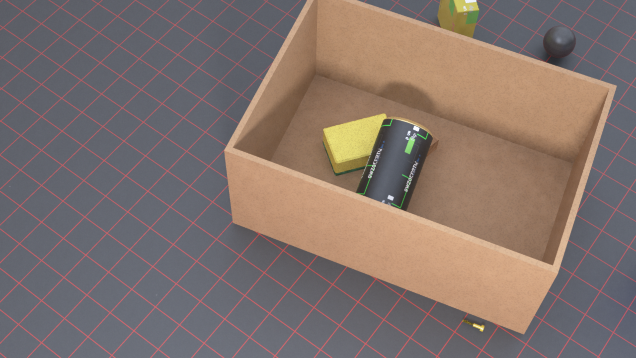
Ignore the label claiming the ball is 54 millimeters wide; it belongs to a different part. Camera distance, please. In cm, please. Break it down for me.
Physical span: about 4.3 cm
Opposite edges: (543, 42), (575, 42)
Span in the image = 575 - 543 = 32 px
Focal length: about 950 px
Distance from the camera = focal length * physical span / span in the image = 950 * 4.3 / 32 = 127.7 cm
